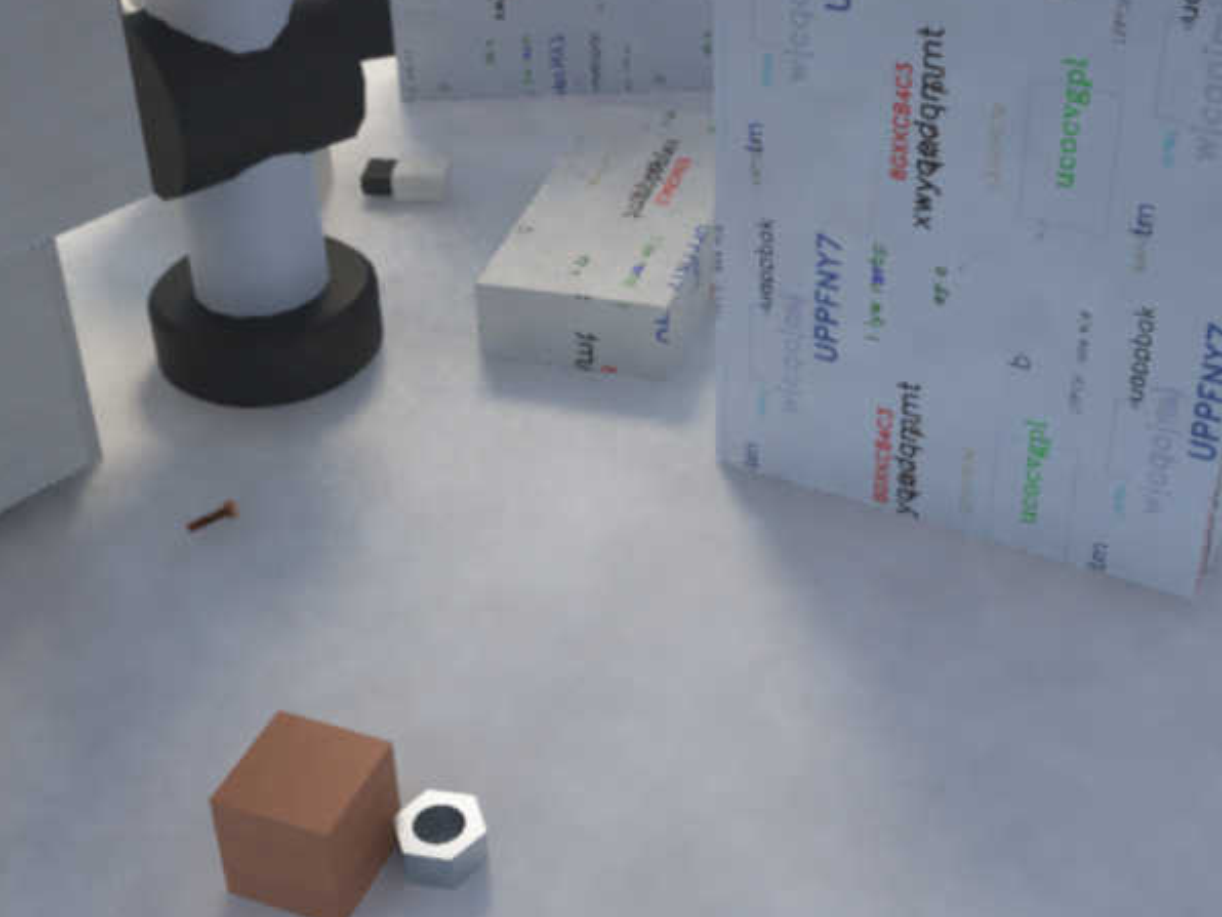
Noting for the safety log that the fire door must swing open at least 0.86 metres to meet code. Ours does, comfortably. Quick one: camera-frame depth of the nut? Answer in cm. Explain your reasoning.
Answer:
Real span ≈ 2.7 cm
Opposite edges: (396, 840), (484, 840)
Span in the image = 484 − 396 = 88 px
Focal length ≈ 1870 px
Distance from the camera = focal length × real span / span in the image = 1870 × 2.7 / 88 = 57.4 cm
